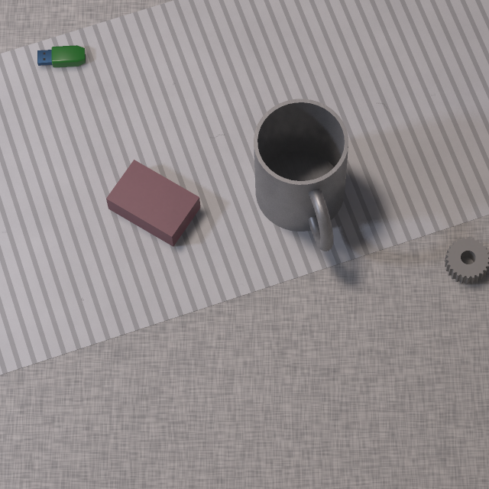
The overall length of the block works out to 7 cm.
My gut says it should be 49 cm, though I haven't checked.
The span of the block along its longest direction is 7 cm.
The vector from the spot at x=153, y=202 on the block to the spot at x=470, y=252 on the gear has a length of 25 cm.
